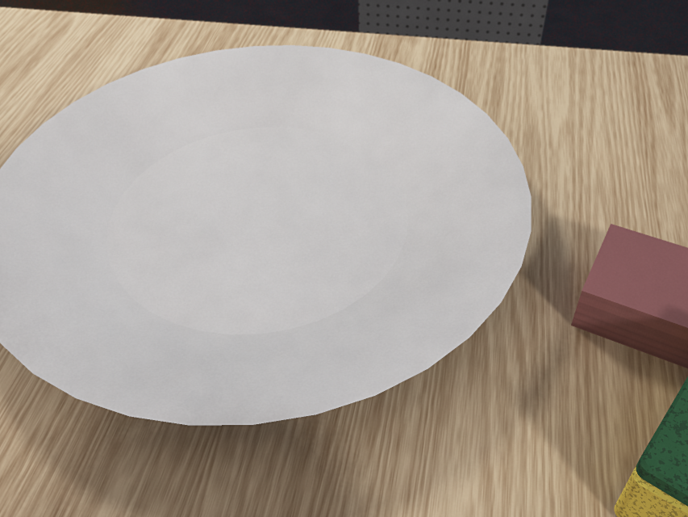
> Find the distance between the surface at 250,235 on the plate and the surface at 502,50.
18 cm
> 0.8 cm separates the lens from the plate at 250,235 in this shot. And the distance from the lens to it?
I think there's been a mix-up: it looks like 28 cm, not 0.8 cm.
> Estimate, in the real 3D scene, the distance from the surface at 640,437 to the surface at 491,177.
10.9 cm
